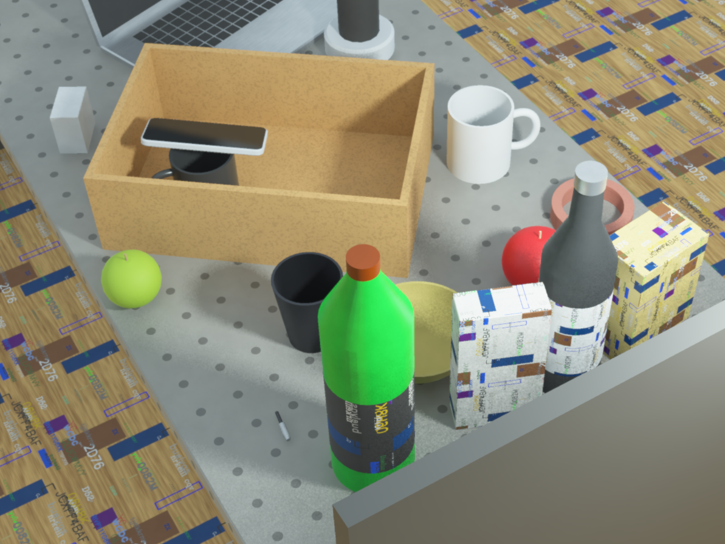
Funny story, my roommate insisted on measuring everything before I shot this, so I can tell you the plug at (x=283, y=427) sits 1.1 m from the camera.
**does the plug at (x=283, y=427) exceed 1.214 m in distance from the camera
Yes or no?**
no

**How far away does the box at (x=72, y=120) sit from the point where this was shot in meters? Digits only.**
1.335

